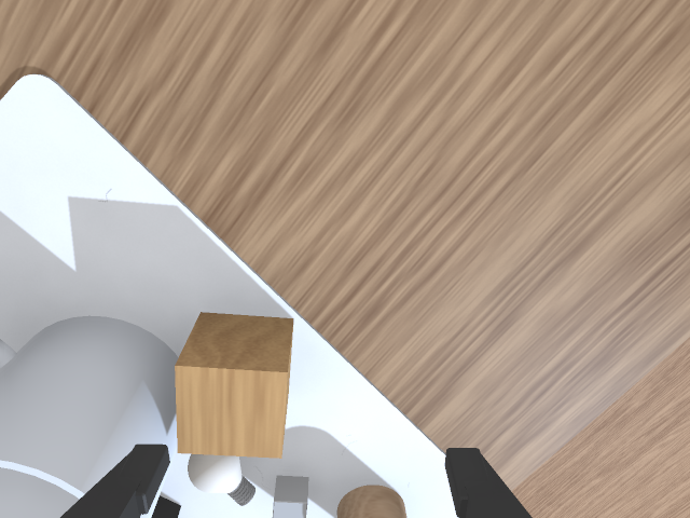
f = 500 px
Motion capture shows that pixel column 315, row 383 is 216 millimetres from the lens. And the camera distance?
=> 216 millimetres.
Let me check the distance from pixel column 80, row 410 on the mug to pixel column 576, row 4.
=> 206 millimetres.
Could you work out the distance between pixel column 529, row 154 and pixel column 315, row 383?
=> 127 millimetres.
